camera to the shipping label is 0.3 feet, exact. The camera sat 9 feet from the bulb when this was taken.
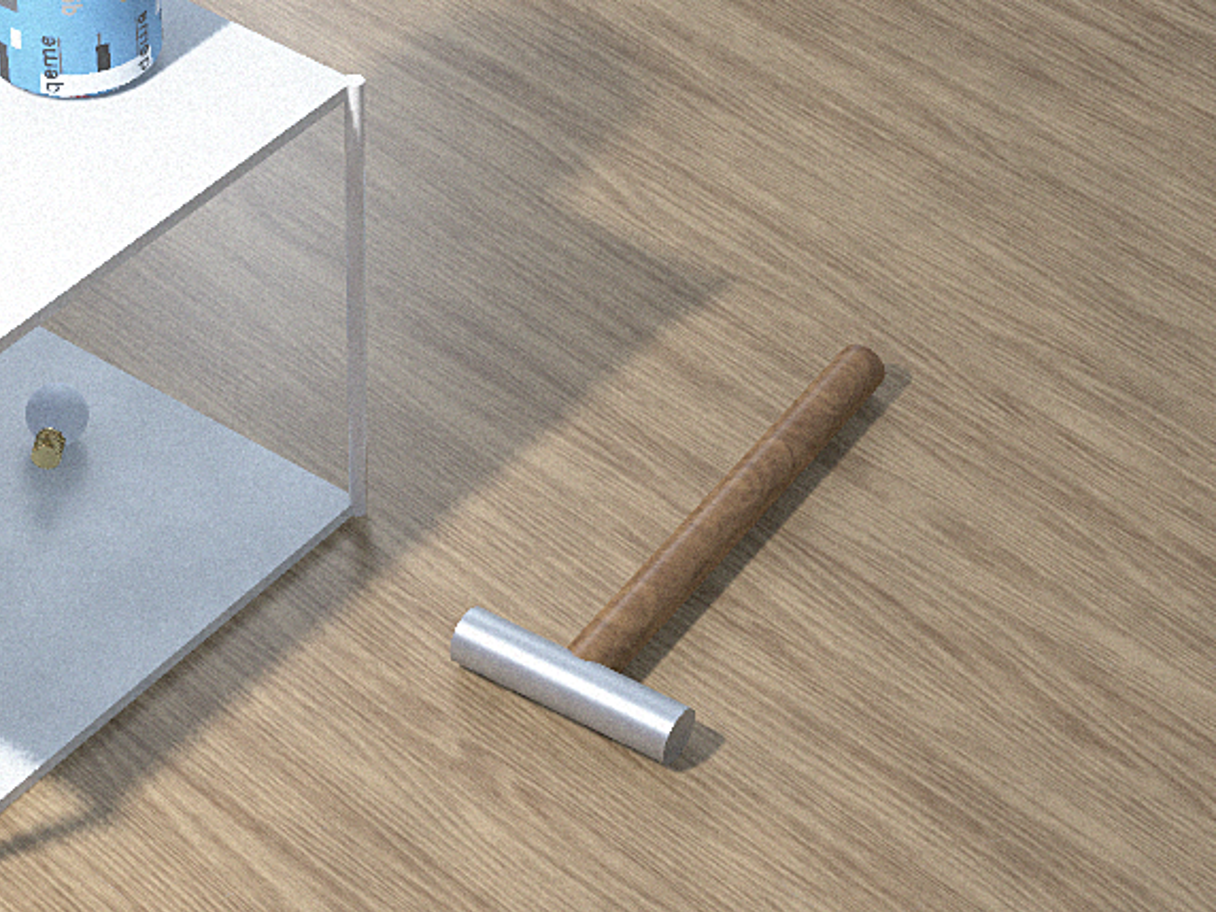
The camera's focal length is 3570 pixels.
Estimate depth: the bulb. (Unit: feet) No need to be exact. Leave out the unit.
9
